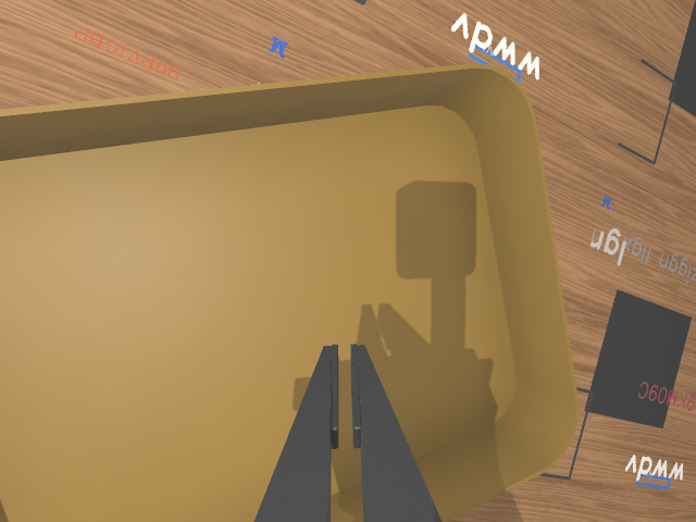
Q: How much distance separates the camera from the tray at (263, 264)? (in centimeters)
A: approximately 17.3 cm
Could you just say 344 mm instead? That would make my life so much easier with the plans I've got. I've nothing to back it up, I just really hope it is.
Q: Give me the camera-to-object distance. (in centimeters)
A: approximately 17.3 cm
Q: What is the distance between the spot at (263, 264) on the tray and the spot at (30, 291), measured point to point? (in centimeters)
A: approximately 10 cm
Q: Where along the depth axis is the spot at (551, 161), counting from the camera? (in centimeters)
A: approximately 22.5 cm
